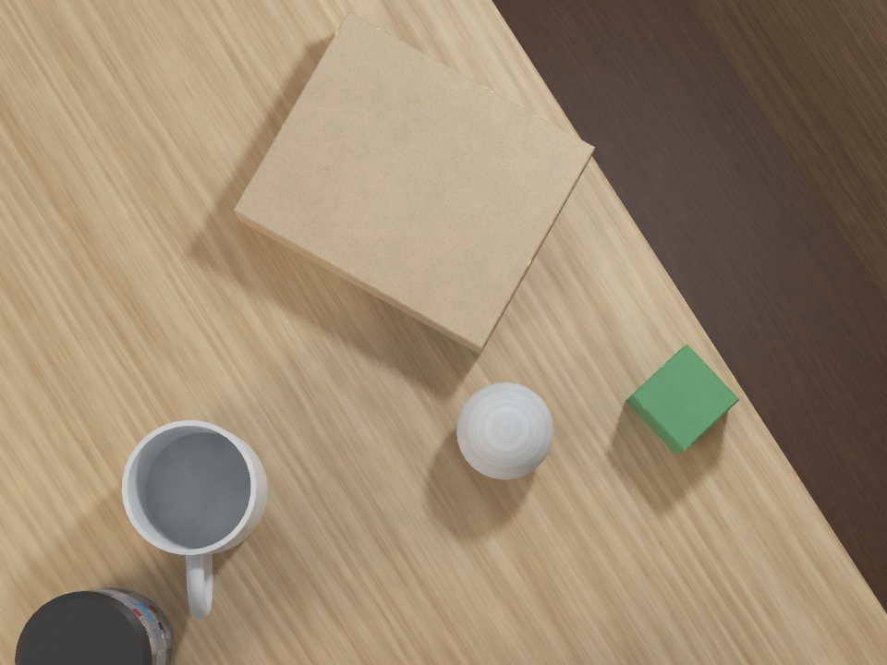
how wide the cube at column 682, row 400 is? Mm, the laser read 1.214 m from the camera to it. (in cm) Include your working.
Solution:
Distance: about 121.4 cm (from the question)
Opposite edges: (651, 429), (712, 371)
Span in the image = sqrt((712 - 651)^2 + (429 - 371)^2) = 84 px
Focal length: about 2090 px
Actual span = distance * span in the image / focal length = 121.4 * 84 / 2090 = 4.9 cm
